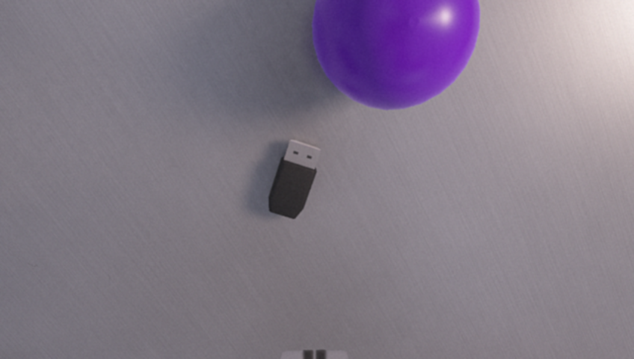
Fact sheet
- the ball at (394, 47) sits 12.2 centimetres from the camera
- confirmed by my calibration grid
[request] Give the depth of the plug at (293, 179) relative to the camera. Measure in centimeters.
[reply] 18.3
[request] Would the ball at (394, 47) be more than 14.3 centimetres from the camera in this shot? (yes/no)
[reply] No
